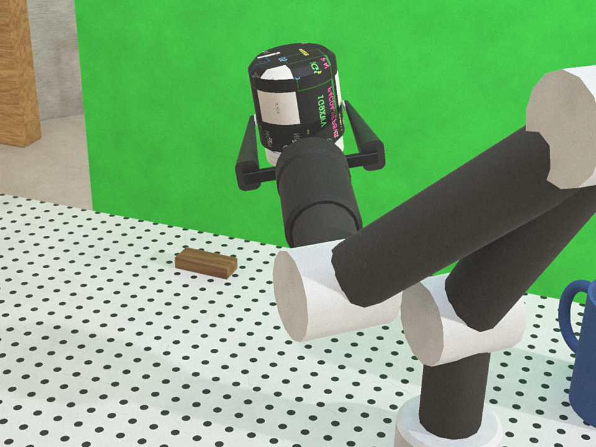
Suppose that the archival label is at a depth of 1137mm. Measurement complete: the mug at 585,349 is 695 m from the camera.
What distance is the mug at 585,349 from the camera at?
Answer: I think there's been a mix-up: it looks like 695mm, not 695 m.
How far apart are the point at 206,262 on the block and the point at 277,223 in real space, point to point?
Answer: About 364mm.
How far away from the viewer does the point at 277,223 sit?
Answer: Around 1255mm.
